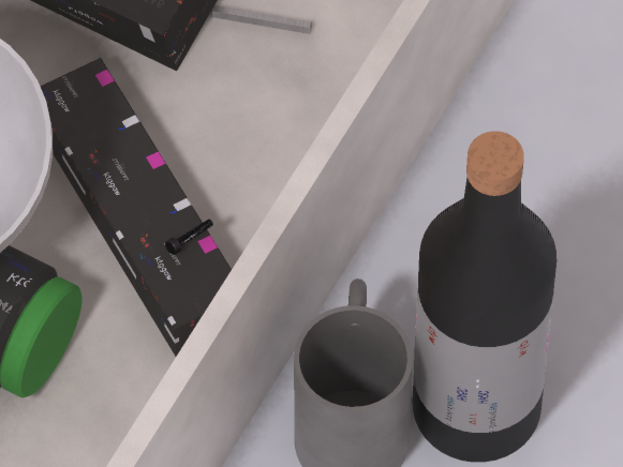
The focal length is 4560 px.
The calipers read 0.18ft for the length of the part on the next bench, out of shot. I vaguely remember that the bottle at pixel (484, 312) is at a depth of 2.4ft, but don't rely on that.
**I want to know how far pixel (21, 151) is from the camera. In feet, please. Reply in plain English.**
It's roughly 8.6ft from the lens.

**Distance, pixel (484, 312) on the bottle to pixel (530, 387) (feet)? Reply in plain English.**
They're about 0.4ft apart.

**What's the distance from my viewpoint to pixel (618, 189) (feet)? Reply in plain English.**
Approximately 9ft.

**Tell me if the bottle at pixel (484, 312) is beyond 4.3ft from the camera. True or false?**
true

